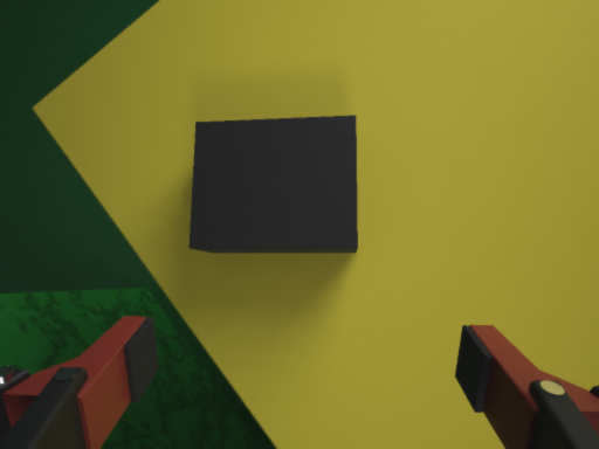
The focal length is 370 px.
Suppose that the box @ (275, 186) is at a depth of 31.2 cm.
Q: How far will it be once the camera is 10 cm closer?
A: That would be 21.2 cm.
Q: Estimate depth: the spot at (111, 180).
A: Depth: 39.6 cm.
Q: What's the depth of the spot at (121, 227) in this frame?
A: Depth: 38.7 cm.
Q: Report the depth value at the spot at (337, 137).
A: That's 31.2 cm.
